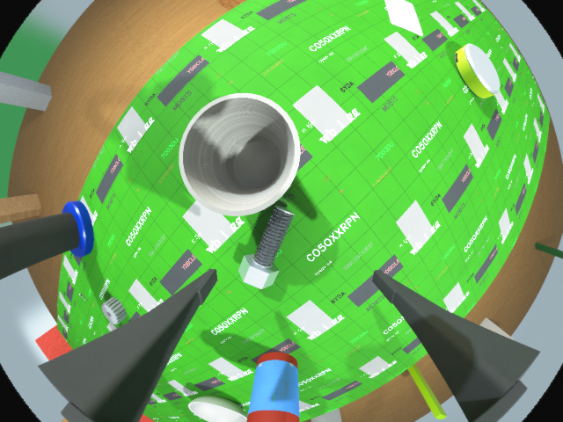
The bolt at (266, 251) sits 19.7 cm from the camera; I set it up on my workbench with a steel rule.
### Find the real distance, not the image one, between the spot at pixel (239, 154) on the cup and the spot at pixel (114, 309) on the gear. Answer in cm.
33.7

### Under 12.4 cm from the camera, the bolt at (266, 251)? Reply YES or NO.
NO.

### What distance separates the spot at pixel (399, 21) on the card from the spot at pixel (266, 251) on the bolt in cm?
40

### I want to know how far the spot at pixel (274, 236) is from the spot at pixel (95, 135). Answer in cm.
212.9

